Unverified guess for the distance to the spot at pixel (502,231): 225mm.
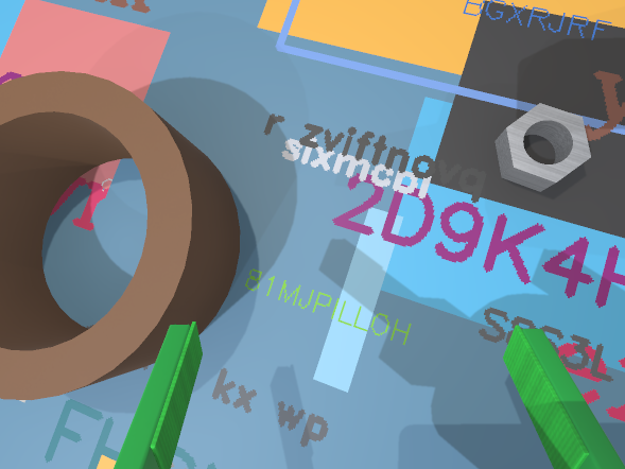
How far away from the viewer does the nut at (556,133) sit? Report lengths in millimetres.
152
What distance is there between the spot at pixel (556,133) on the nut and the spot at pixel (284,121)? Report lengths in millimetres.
104
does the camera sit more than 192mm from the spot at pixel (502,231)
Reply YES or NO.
NO
